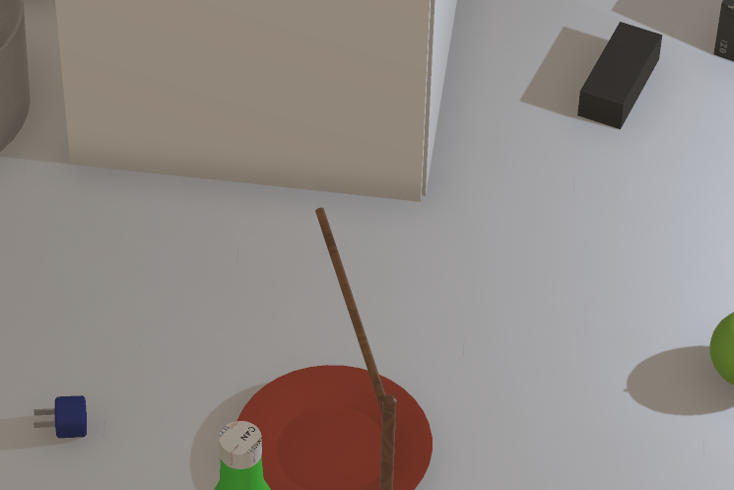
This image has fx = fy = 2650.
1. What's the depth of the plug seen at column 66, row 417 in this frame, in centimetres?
214 cm
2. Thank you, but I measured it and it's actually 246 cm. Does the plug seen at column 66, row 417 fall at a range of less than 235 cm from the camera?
no
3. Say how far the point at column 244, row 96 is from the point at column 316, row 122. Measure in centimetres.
8 cm
